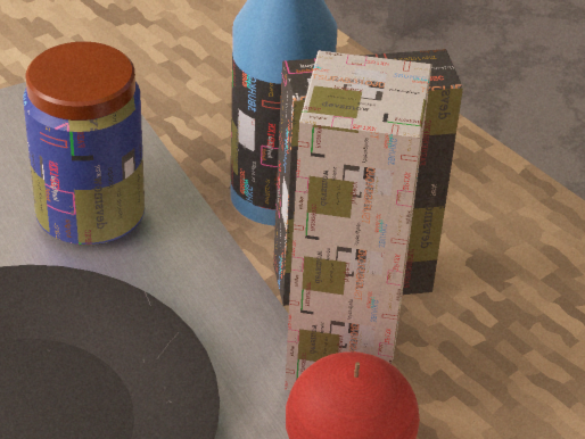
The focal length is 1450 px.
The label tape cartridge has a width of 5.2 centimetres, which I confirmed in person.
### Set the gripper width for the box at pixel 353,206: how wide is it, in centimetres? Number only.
6.4

